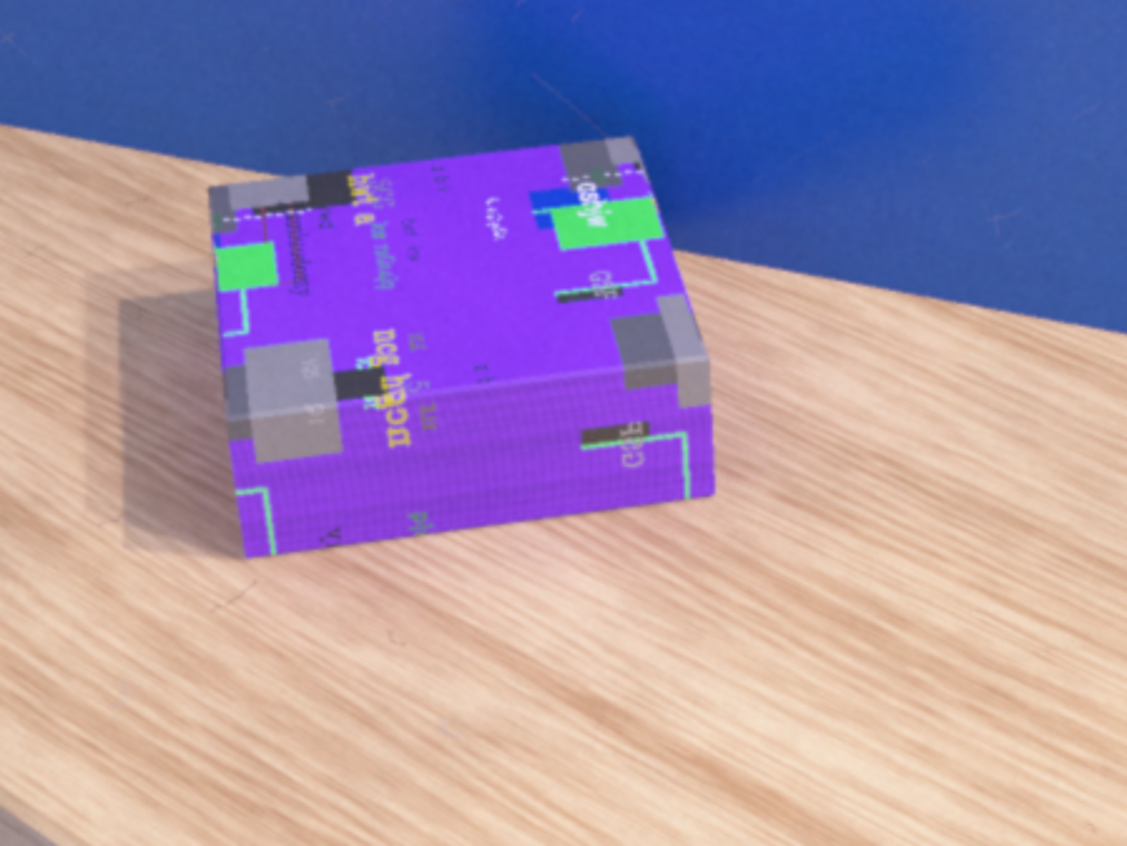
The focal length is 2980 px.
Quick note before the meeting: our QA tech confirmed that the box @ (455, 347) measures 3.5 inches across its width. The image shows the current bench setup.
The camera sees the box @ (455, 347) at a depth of 22 inches.
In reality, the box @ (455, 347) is 3.5 inches wide.
